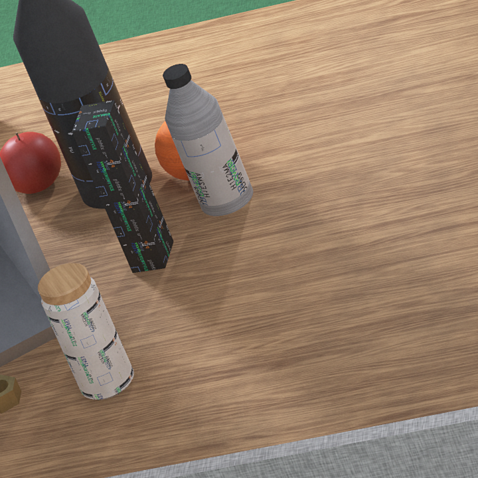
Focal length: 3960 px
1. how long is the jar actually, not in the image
Maybe 0.16m.
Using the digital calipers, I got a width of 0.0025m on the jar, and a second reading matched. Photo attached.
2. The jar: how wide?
Roughly 0.06m. The 0.0025m figure must have the wrong number or unit.
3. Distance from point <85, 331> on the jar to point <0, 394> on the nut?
Just about 0.15m.
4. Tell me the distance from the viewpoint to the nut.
Roughly 4.35m.
